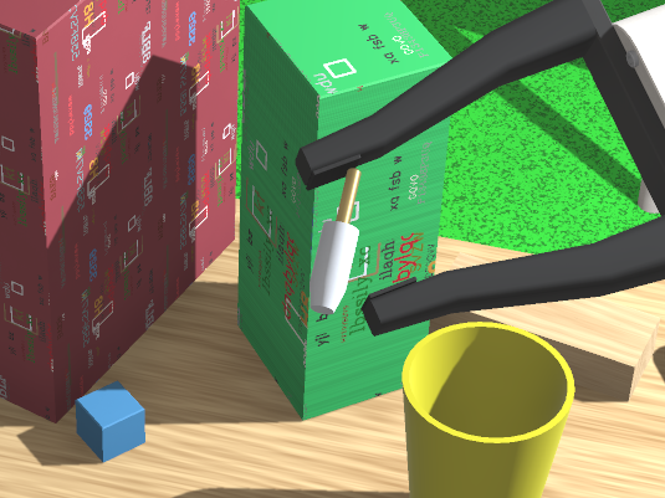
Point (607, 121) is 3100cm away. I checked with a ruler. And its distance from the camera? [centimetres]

I think there's been a mix-up: it looks like 224.9cm, not 3100cm.

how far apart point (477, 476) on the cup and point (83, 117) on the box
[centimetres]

22.7cm

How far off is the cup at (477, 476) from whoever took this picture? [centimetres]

93.1cm

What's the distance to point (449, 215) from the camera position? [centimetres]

212.7cm

